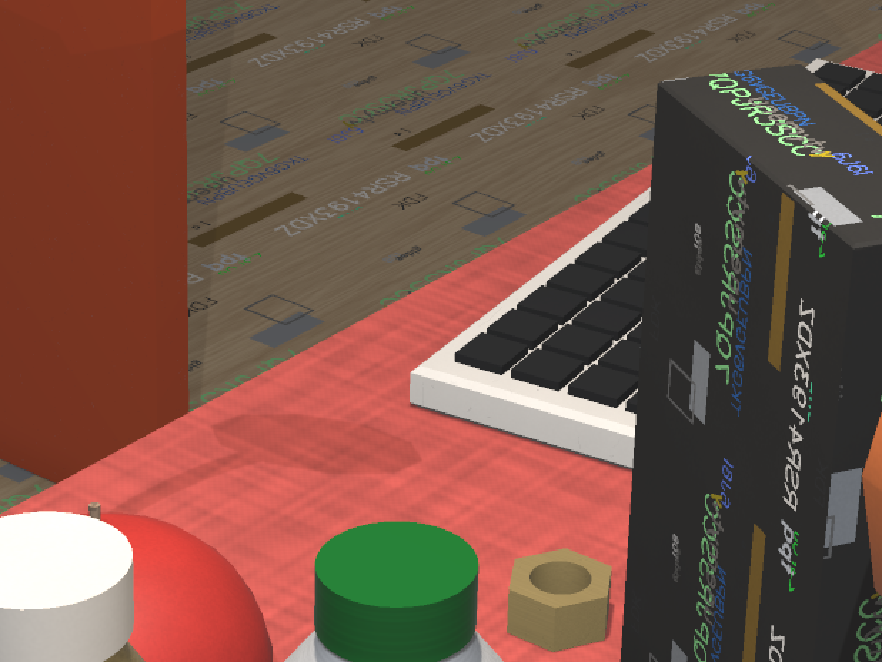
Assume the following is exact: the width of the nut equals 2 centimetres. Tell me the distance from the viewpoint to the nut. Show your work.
True span ~ 2.0 cm (from the question)
Opposite edges: (508, 596), (609, 603)
Span in the image = sqrt((609 - 508)**2 + (603 - 596)**2) = 101 px
Focal length ~ 2850 px
Distance = focal length * true span / span in the image = 2850 * 2.0 / 101 = 56.4 cm
